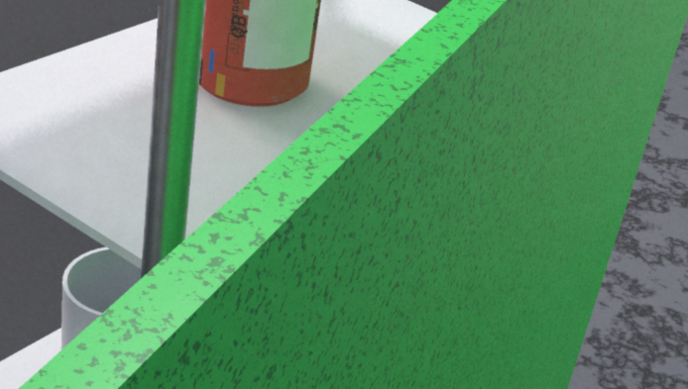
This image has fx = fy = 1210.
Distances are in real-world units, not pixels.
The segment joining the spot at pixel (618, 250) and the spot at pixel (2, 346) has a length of 204.9 cm.
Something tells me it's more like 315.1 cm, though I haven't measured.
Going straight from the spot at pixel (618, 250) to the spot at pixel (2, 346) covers 204.9 cm.
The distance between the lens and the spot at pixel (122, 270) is 91.7 cm.
